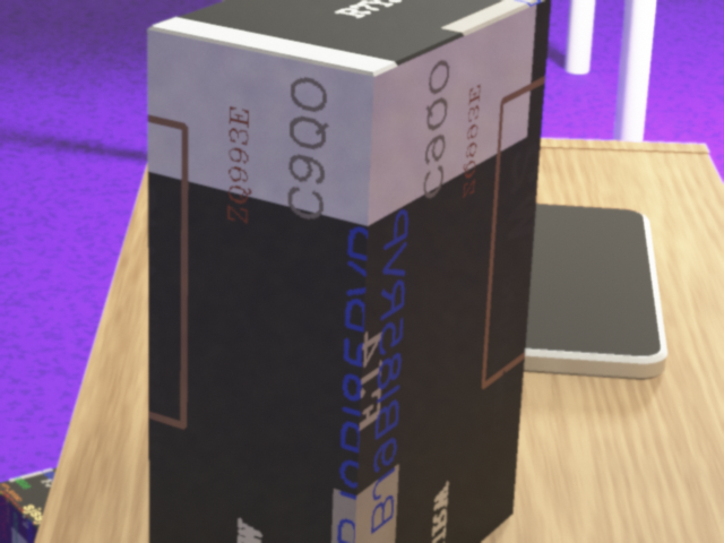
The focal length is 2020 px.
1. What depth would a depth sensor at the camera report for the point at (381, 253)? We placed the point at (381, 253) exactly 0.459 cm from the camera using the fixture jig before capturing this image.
It looks closer to 0.459 m, so I'd double-check that 0.459 cm.
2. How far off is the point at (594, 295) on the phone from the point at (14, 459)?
Estimated: 0.78 m.
